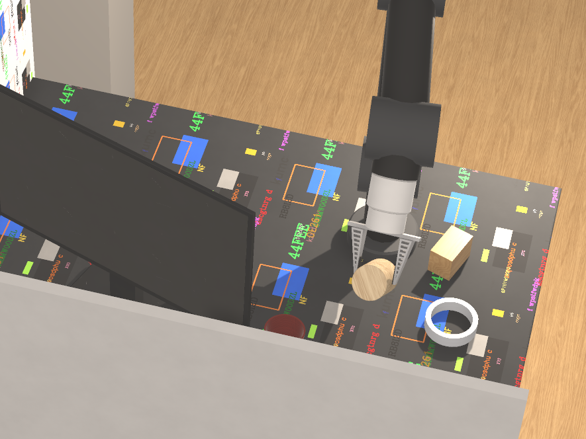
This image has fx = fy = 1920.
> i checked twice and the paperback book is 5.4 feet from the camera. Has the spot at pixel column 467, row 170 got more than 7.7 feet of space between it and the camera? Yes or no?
Yes
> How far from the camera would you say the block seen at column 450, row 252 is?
It's about 11.5 feet away.
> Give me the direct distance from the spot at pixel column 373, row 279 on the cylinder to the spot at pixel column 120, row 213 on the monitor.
It comes to 1.6 feet.
